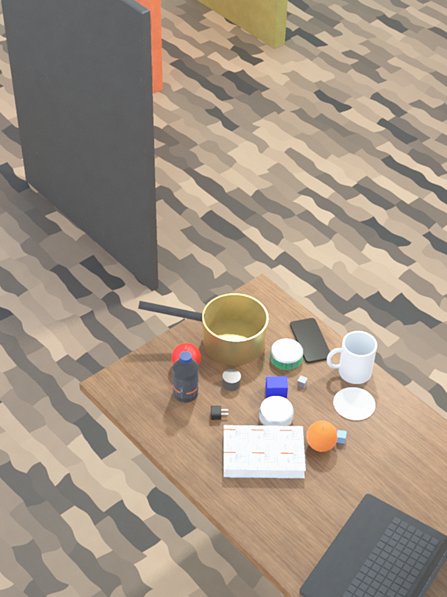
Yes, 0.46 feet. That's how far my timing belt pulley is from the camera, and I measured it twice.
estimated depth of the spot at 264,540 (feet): 8
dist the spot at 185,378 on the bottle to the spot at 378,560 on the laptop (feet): 2.1
